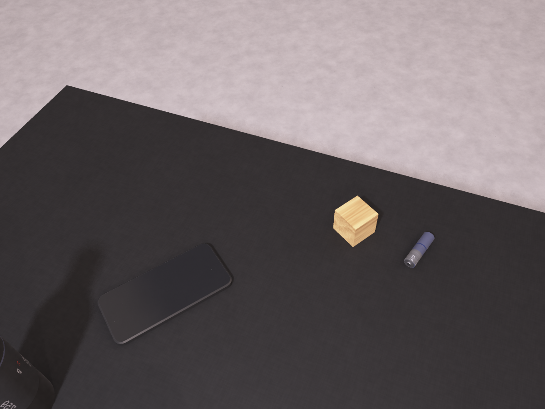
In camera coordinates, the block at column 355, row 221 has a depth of 59.4 centimeters.
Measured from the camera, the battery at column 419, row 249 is 59.2 centimeters away.
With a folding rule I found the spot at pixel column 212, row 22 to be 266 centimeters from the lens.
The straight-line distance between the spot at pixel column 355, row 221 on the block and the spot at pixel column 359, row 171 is 12.2 centimeters.
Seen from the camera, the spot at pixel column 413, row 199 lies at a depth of 65.8 centimeters.
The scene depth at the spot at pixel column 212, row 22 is 266 centimeters.
